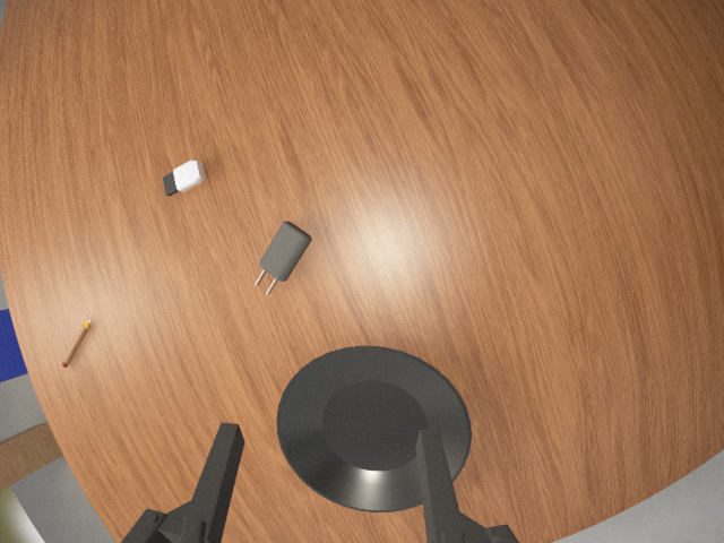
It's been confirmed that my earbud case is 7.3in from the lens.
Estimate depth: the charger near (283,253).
About 11.3in
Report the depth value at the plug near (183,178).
About 11.9in
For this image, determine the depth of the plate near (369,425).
About 11.8in
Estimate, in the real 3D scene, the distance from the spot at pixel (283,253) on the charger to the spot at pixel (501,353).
About 7.7in
